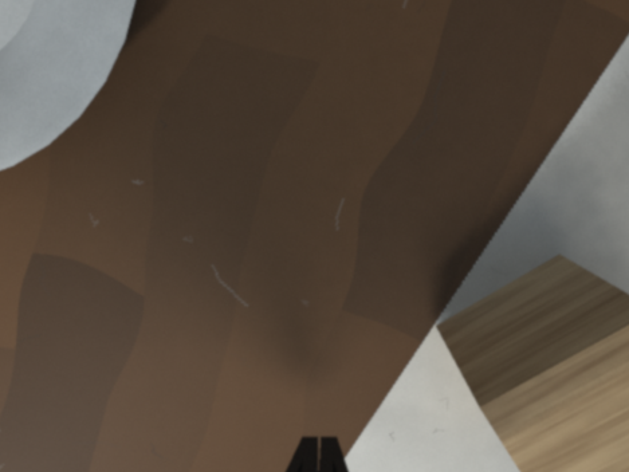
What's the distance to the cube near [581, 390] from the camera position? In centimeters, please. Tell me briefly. Depth: 12.2 cm.
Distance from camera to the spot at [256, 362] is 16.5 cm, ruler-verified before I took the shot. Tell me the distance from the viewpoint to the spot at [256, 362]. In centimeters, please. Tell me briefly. That's 16.5 cm.
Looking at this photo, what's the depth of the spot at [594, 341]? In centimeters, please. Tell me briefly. 11 cm.
